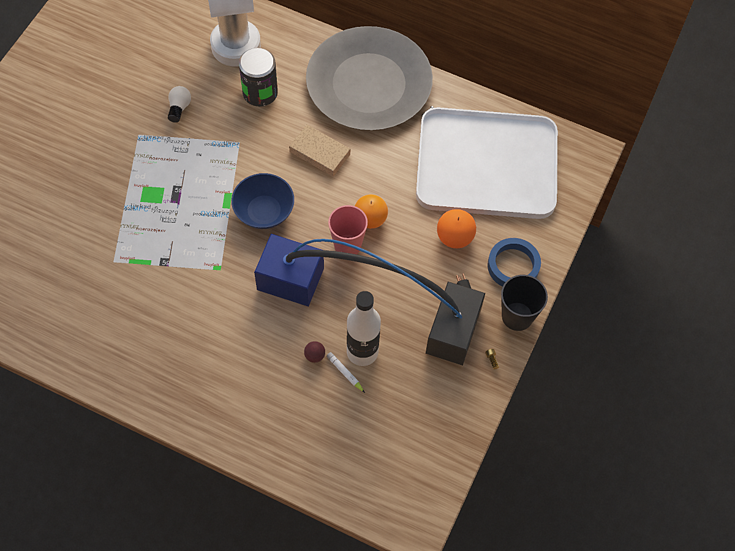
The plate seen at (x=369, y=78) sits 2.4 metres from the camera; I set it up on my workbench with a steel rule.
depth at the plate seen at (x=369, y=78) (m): 2.4
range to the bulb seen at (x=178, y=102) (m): 2.32
